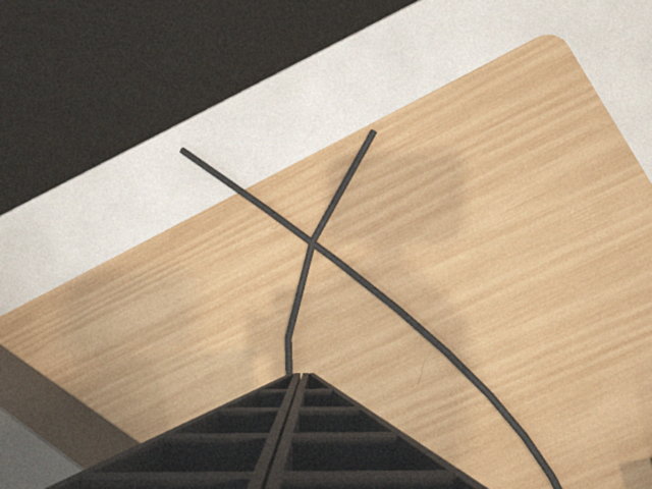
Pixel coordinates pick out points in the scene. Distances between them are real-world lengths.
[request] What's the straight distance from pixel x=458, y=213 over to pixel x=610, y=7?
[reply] They're about 12.3 centimeters apart.
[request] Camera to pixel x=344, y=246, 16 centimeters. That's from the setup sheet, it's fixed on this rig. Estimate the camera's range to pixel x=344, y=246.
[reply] That's given as 16 centimeters.
